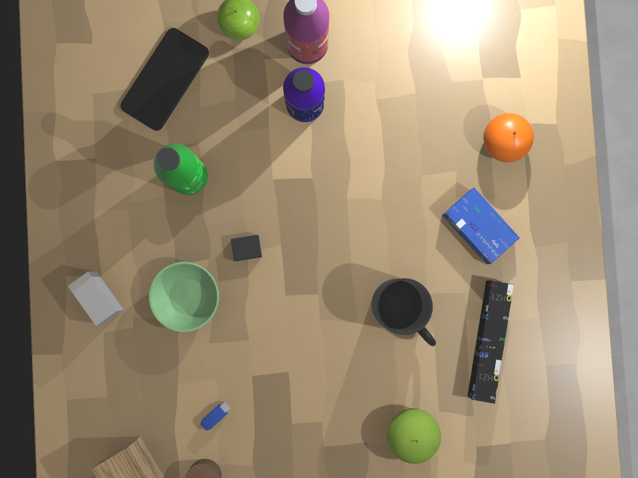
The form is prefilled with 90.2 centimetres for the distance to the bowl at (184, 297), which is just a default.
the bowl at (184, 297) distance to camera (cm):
122.5
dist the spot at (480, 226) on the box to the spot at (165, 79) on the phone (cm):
55
